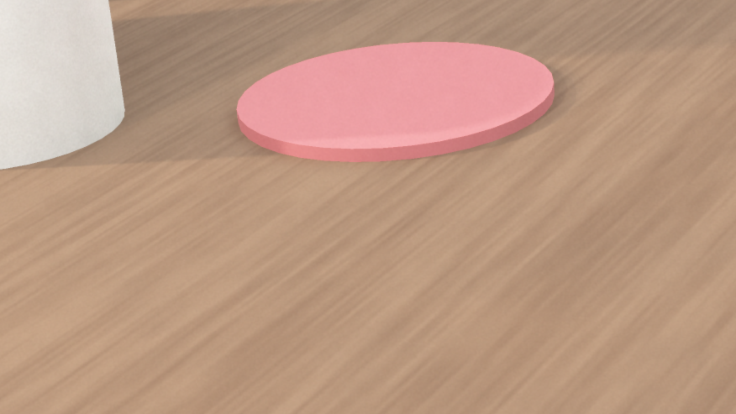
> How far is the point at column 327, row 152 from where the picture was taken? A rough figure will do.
The depth of the point at column 327, row 152 is 21 inches.
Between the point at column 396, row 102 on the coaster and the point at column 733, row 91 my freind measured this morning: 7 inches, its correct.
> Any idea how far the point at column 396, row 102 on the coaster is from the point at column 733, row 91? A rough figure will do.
A straight line from the point at column 396, row 102 on the coaster to the point at column 733, row 91 would be 7 inches long.
